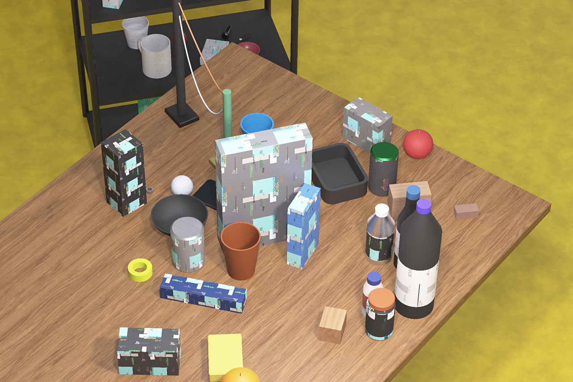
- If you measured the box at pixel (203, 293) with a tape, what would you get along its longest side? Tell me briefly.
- Roughly 0.6 ft.
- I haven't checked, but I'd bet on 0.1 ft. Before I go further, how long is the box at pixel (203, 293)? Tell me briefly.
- About 0.6 ft, I think.
